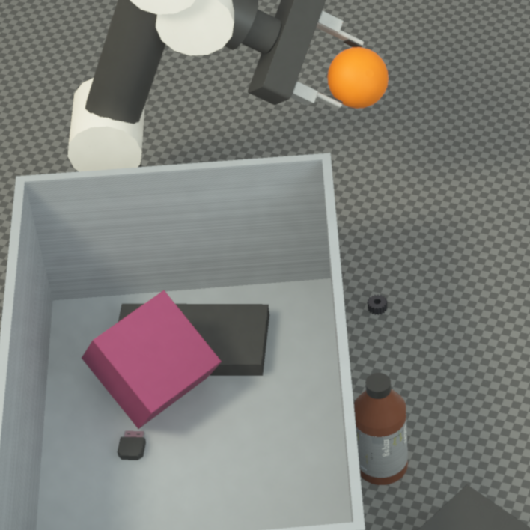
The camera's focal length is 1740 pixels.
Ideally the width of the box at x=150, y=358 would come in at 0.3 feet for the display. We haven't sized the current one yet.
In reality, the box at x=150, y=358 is 0.4 feet wide.
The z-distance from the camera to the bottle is 6.8 feet.
